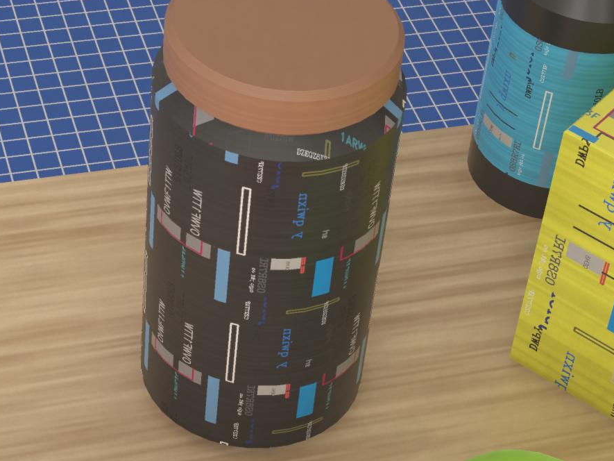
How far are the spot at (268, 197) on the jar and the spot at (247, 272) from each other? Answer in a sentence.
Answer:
The Euclidean distance from the spot at (268, 197) on the jar to the spot at (247, 272) measures 2.9 centimeters.
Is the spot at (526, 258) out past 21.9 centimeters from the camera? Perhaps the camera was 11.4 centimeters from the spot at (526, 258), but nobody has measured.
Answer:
yes
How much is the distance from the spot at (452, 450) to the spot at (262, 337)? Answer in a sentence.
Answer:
Measured in 3D, the distance from the spot at (452, 450) to the spot at (262, 337) is 8.5 centimeters.
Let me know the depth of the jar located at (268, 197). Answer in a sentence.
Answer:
The camera sees the jar located at (268, 197) at a depth of 47.8 centimeters.
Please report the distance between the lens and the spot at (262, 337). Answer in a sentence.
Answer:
Along the camera's viewing axis, the spot at (262, 337) is 51.5 centimeters out.
